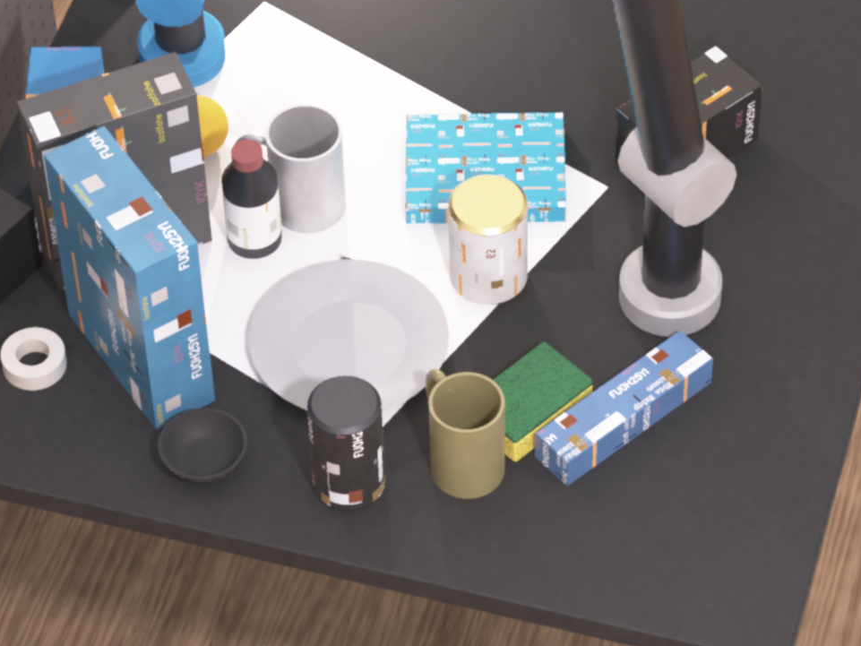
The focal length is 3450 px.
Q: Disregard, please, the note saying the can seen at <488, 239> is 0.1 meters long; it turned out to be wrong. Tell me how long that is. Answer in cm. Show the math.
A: Distance ≈ 323.5 cm
Edge pixels: (487, 175), (487, 304)
Size in pixels = 304 - 175 = 129 px
True size = distance · size in pixels / focal length = 323.5 · 129 / 3450 = 12.1 cm
